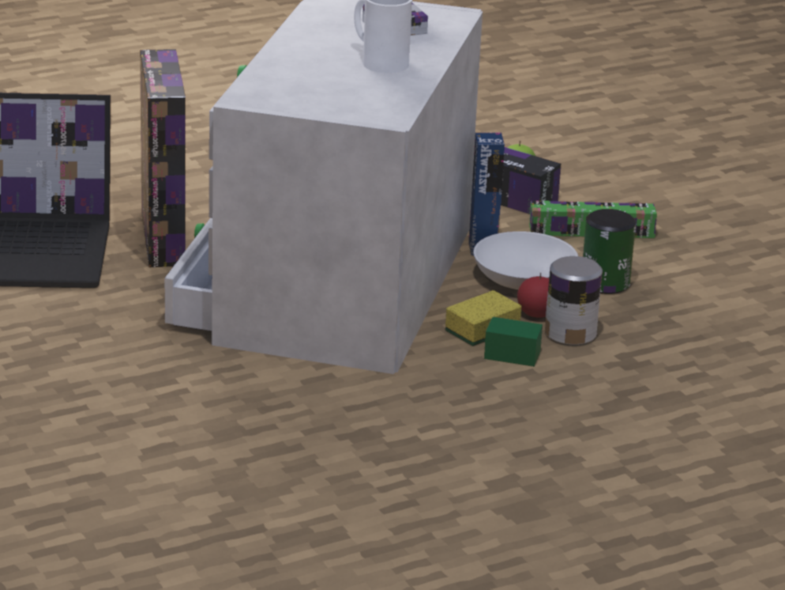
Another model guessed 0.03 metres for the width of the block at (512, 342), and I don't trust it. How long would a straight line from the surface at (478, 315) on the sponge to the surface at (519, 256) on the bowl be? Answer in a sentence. The direct distance between the surface at (478, 315) on the sponge and the surface at (519, 256) on the bowl works out to 0.26 metres.
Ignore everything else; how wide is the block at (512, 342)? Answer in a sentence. Width-wise, the block at (512, 342) comes in at 0.08 metres.
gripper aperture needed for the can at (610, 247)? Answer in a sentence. Measured across, the can at (610, 247) comes to 0.07 metres.
